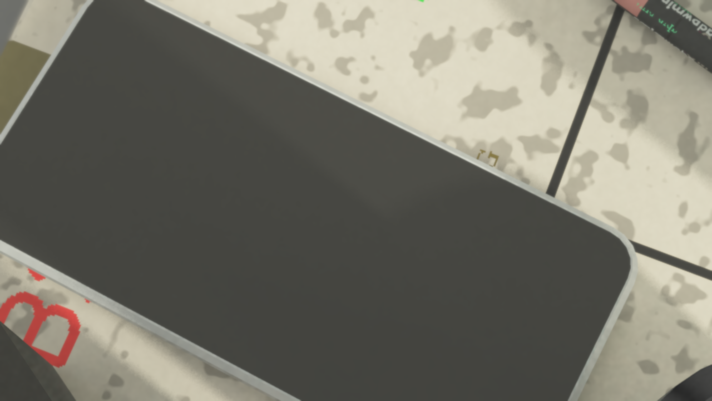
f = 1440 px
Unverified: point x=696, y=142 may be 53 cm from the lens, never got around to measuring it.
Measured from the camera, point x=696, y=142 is 36 cm away.
